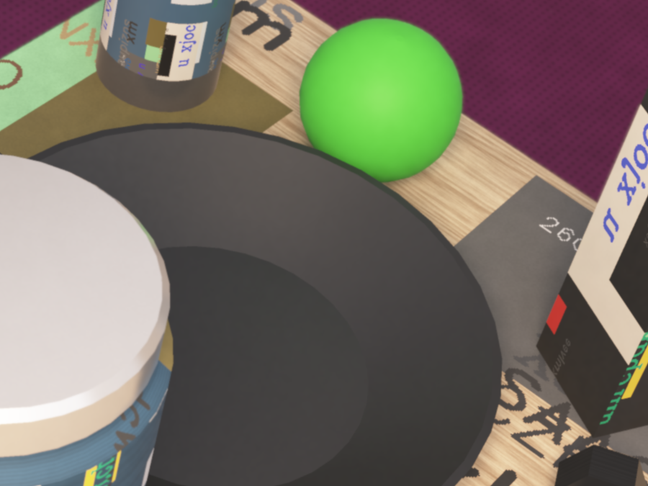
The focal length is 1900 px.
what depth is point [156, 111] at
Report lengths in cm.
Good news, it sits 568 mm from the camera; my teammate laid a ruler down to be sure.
56.8 centimeters
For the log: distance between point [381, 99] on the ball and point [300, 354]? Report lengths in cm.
7.7 centimeters
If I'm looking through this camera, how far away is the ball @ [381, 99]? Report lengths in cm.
53.2 centimeters
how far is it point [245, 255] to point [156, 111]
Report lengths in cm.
6.4 centimeters
